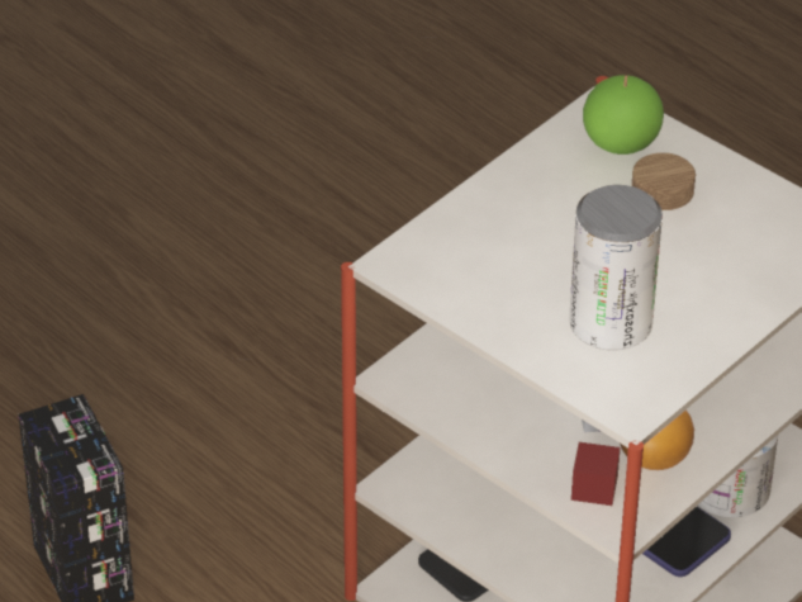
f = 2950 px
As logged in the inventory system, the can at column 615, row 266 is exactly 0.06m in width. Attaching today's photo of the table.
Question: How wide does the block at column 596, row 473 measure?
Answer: approximately 0.03m

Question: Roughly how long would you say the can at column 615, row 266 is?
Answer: approximately 0.12m

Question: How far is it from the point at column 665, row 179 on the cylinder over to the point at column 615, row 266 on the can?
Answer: approximately 0.19m

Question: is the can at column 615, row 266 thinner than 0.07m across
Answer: yes

